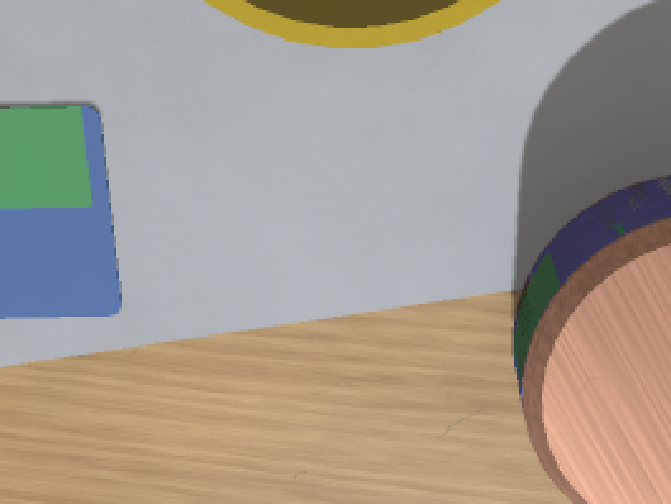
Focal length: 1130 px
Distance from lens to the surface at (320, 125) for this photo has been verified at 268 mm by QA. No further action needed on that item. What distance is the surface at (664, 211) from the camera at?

roughly 243 mm

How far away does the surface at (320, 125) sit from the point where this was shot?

268 mm

